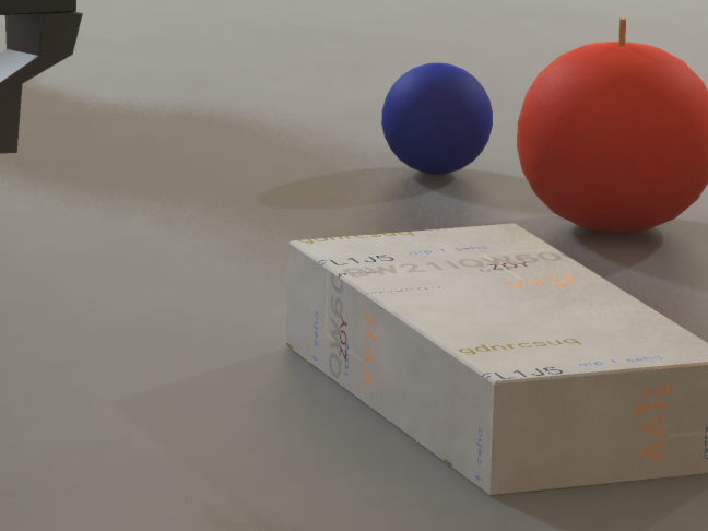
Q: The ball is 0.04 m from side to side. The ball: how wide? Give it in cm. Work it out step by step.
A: True size = 4.0 cm (given)
There's nothing to calculate: the width is 4.0 cm.
